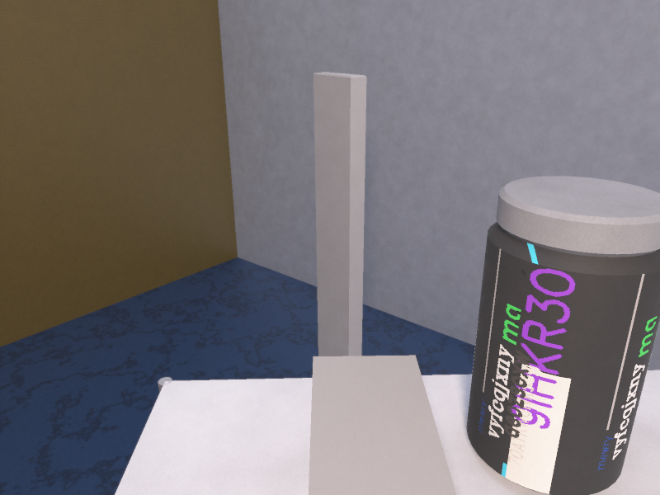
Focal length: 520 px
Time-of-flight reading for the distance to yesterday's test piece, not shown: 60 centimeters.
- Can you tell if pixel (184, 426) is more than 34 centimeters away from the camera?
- No.
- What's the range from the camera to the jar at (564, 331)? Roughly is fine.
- 20 centimeters.
